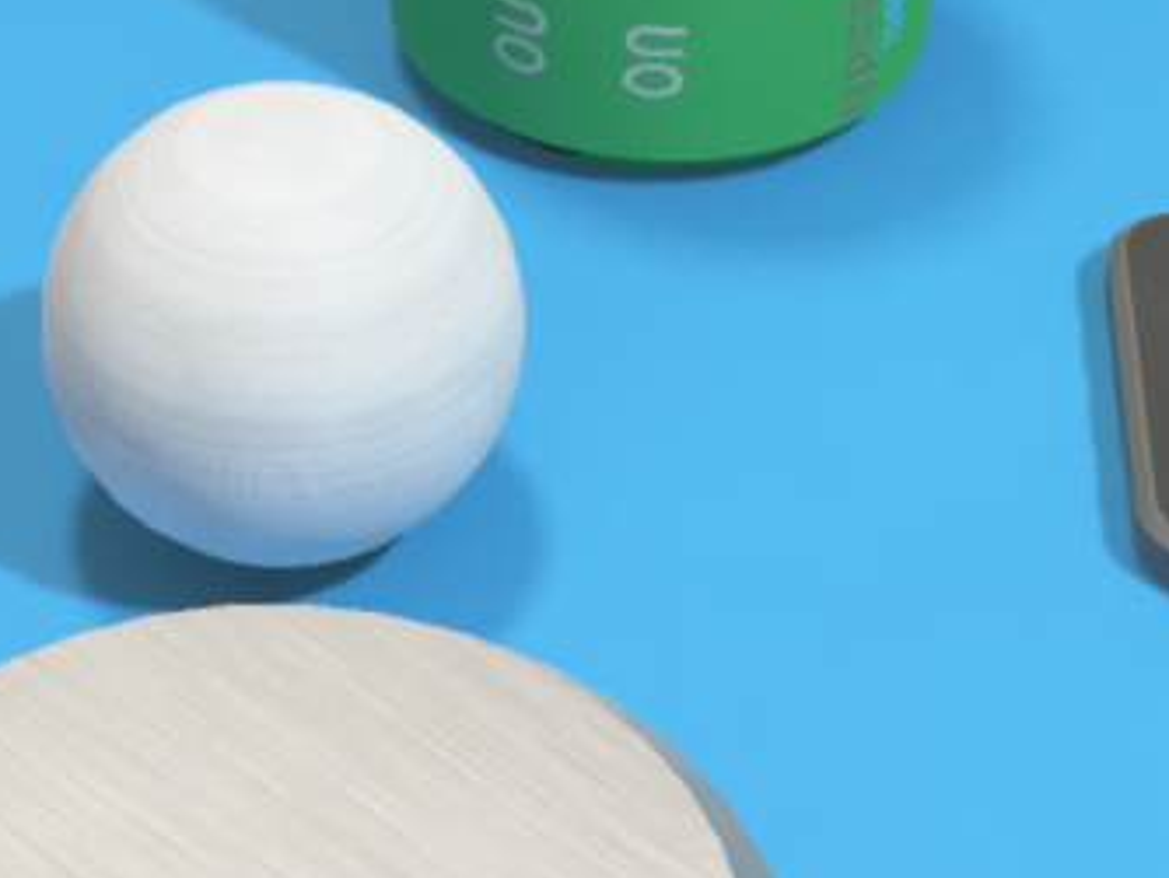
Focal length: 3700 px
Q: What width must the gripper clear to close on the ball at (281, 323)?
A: Roughly 0.055 m.
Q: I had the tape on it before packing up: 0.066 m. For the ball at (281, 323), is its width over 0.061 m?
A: Yes.
